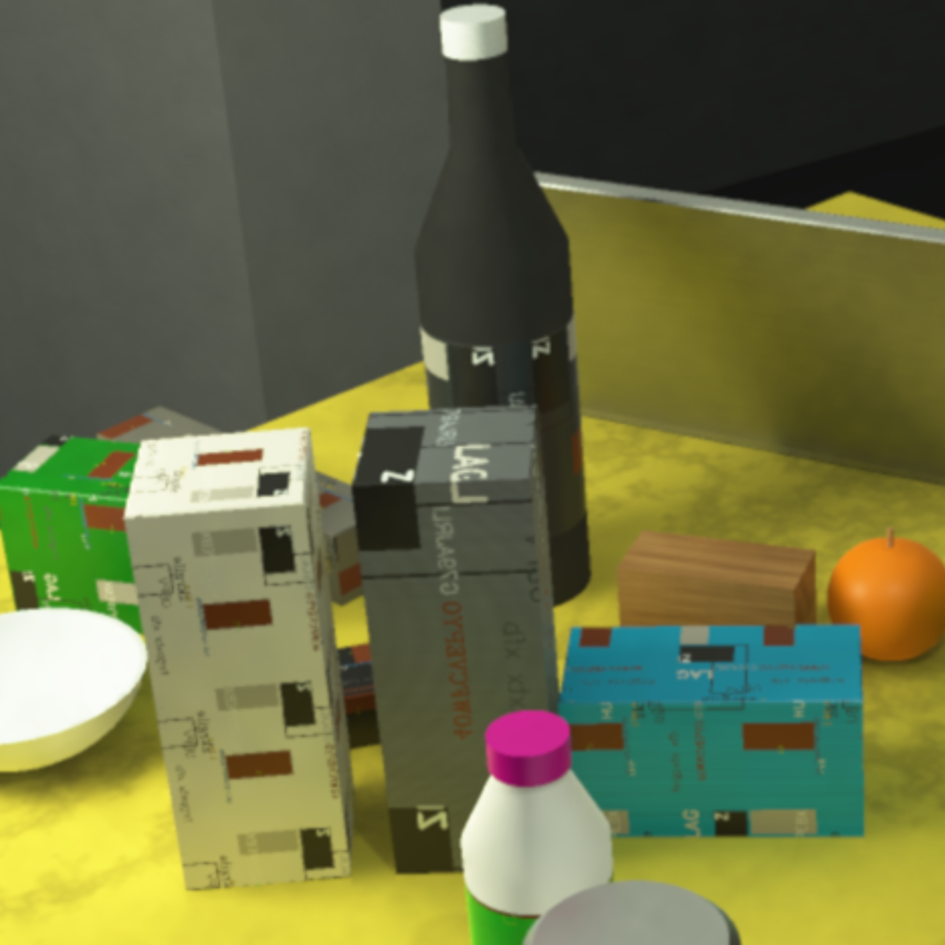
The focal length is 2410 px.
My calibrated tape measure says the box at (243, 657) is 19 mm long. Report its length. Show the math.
19 mm can't be right, so I'll go by the picture.
Distance ≈ 101.5 cm
Endpoints: (213, 436), (268, 883)
Apparent span = sqrt((268 - 213)^2 + (883 - 436)^2) = 450 px
True span = distance * apparent span / focal length = 101.5 * 450 / 2410 = 19.0 cm
